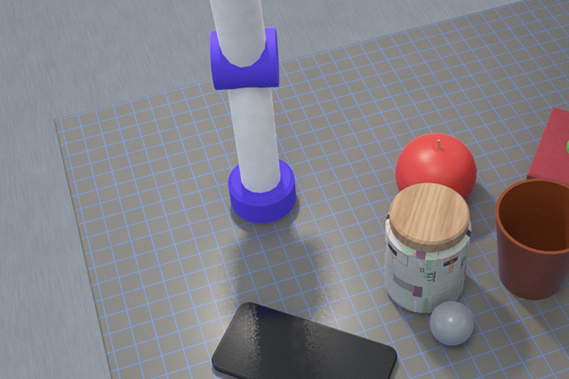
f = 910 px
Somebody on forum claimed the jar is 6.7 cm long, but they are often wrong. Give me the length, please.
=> 12.4 cm
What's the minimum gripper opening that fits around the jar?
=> 7.3 cm
